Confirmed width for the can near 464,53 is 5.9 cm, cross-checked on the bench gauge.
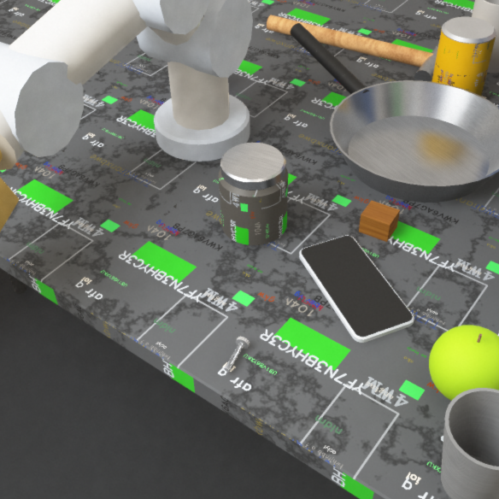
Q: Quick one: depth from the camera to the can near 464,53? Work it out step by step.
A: Actual span = 5.9 cm (as stated)
Opposite edges: (438, 47), (490, 59)
Span in the image = sqrt((490 - 438)^2 + (59 - 47)^2) = 53 px
Focal length ≈ 710 px
Depth = focal length * actual span / span in the image = 710 * 5.9 / 53 = 79.0 cm
